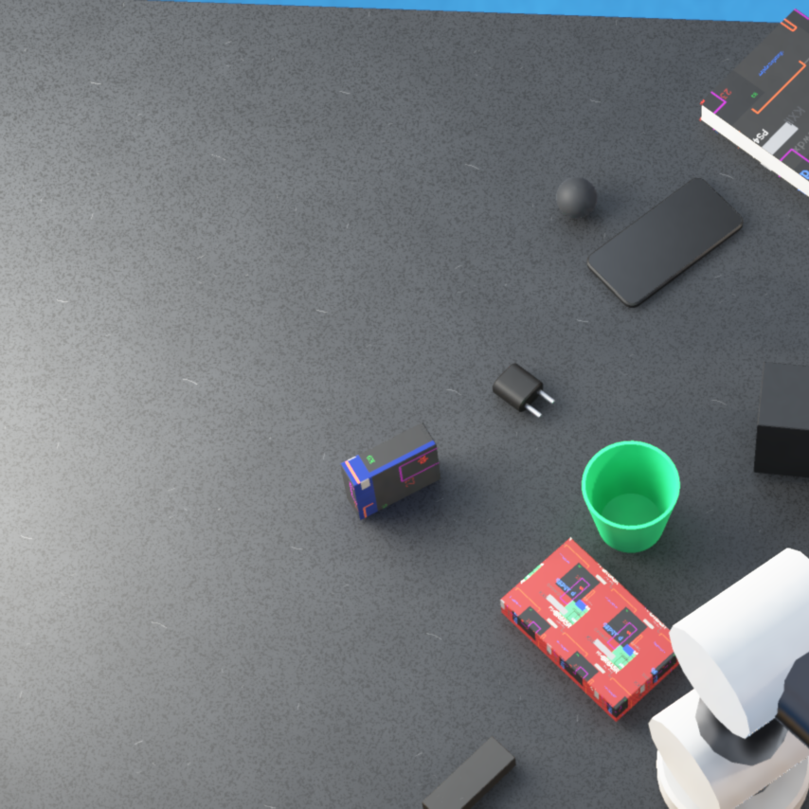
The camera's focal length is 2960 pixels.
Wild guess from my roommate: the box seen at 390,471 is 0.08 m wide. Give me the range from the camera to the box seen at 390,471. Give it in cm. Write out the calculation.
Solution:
Actual size ≈ 9.1 cm
Endpoints: (346, 494), (436, 447)
Apparent size = √((436 - 346)² + (494 - 447)²) = 102 px
Distance from the camera = focal length × actual size / apparent size = 2960 × 9.1 / 102 = 264.1 cm
